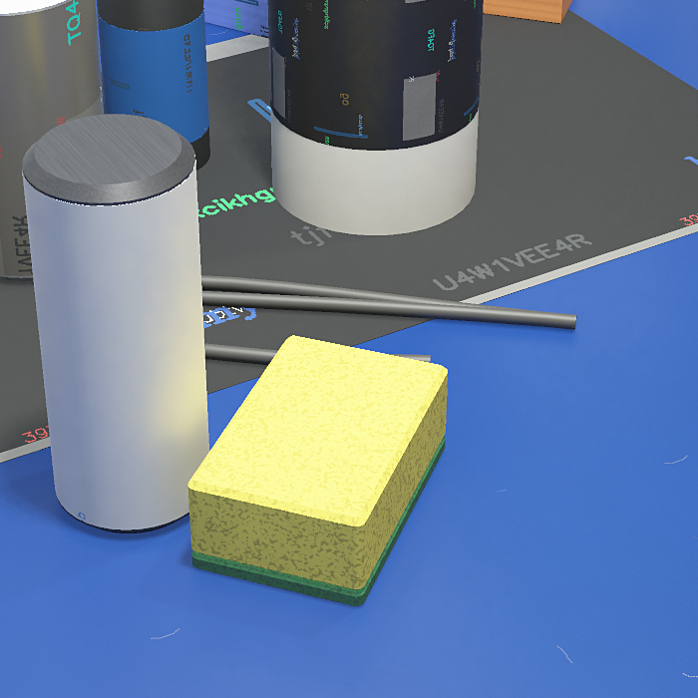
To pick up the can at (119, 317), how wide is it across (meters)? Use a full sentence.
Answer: The width of the can at (119, 317) is 0.052 m.
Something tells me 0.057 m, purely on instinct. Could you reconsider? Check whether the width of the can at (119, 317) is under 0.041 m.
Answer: no
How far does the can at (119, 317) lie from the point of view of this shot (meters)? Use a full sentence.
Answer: The depth of the can at (119, 317) is 0.614 m.
